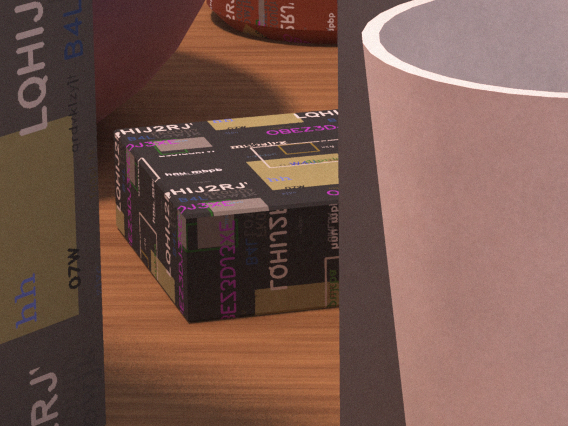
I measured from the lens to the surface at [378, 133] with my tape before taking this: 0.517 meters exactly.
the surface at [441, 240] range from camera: 0.506 meters
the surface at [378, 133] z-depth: 0.517 meters
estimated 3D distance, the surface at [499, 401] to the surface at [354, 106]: 0.1 meters
